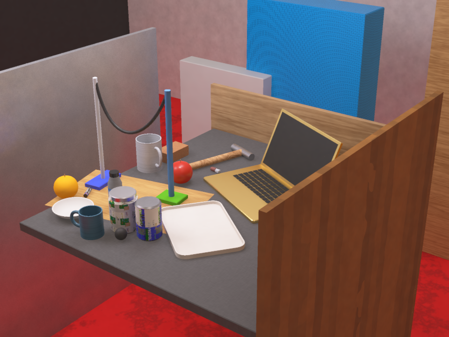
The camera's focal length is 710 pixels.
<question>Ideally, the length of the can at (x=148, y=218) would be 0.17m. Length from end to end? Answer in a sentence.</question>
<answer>The span of the can at (x=148, y=218) along its longest direction is 0.13m.</answer>
